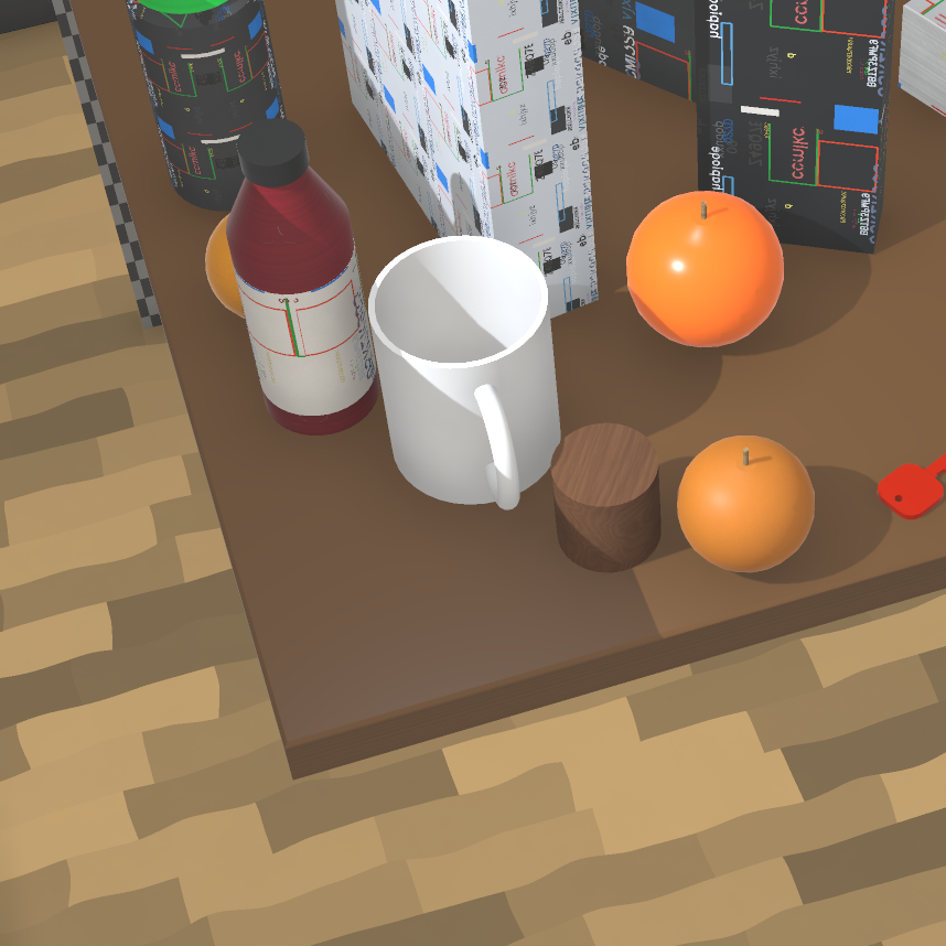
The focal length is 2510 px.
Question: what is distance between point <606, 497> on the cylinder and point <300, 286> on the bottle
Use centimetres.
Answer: 16.8 centimetres.

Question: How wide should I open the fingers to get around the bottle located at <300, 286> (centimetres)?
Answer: 5.5 centimetres.

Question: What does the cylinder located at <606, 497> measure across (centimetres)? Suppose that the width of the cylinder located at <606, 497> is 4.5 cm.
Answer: 4.5 centimetres.

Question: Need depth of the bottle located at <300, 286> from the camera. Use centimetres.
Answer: 107.8 centimetres.

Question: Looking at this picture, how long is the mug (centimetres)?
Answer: 12 centimetres.

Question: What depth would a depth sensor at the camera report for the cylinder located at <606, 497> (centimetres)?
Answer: 106.9 centimetres.

